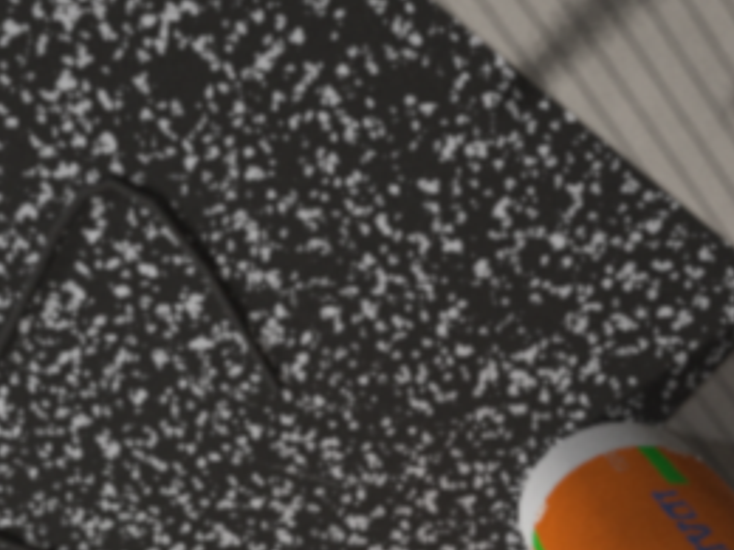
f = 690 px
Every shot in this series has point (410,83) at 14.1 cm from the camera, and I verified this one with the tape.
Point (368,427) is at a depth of 15.9 cm.
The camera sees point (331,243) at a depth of 14.8 cm.
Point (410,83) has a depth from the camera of 14.1 cm.
